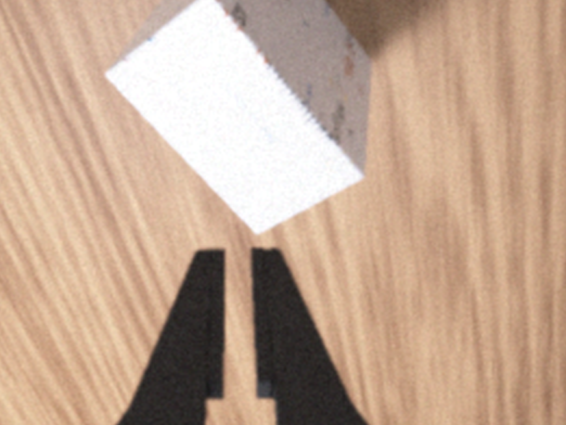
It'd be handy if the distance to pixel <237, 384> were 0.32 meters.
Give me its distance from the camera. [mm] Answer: 416 mm from the camera.
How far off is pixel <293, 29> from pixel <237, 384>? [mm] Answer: About 258 mm apart.
